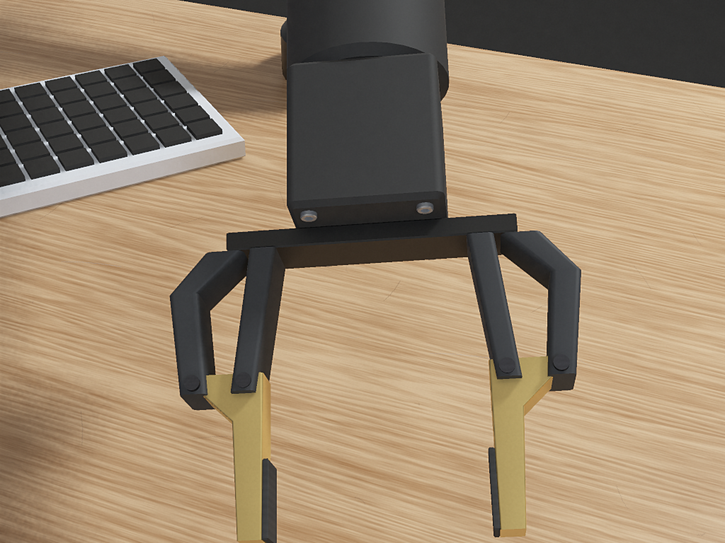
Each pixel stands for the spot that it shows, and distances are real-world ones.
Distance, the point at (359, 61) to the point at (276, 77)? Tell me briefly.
I'd say 417 mm.
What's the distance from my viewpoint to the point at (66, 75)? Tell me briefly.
It's roughly 755 mm from the lens.
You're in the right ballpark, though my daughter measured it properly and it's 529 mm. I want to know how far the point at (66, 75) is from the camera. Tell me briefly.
The depth is 529 mm.
